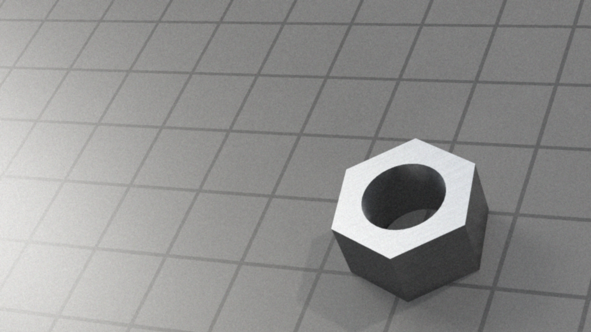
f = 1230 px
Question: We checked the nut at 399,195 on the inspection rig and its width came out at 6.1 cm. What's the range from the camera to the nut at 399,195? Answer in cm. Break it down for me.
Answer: Actual size ~ 6.1 cm (given)
Endpoints: (342, 251), (482, 188)
Size in pixels = sqrt((482 - 342)**2 + (251 - 188)**2) = 154 px
Distance from the camera = focal length * actual size / size in pixels = 1230 * 6.1 / 154 = 48.7 cm
